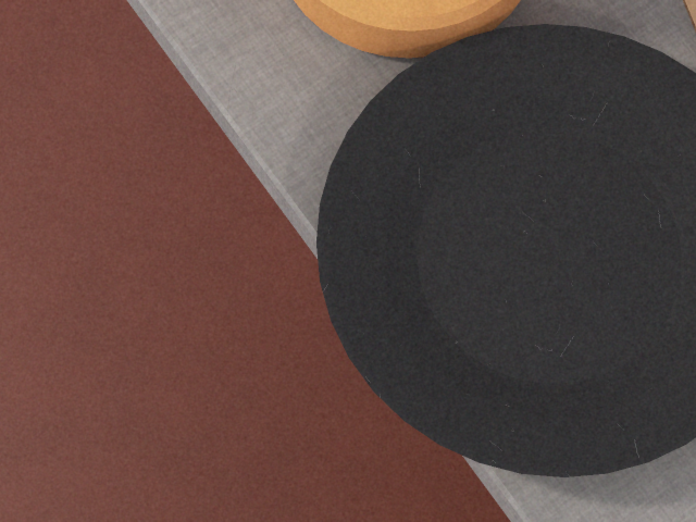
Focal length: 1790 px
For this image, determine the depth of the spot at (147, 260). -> 1.593 m.
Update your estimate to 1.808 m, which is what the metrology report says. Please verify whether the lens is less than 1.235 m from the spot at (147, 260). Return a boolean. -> False
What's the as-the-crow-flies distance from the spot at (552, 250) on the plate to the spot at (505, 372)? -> 0.062 m.
